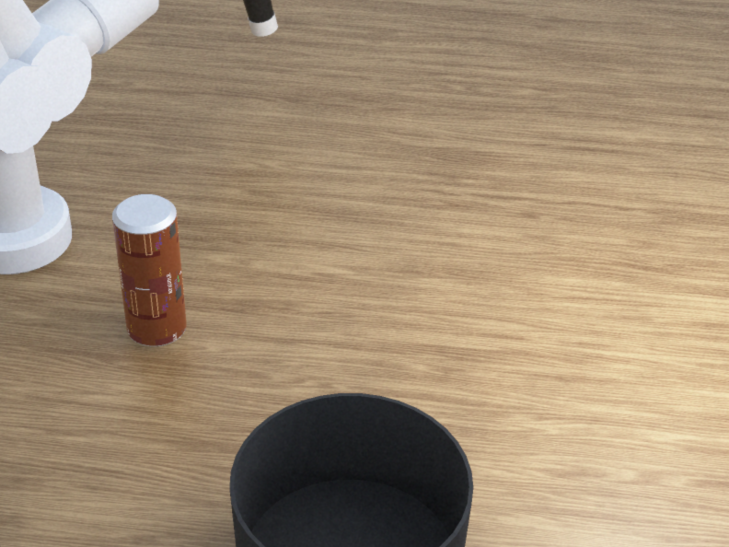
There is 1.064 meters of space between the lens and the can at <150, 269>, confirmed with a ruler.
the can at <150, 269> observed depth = 1.064 meters
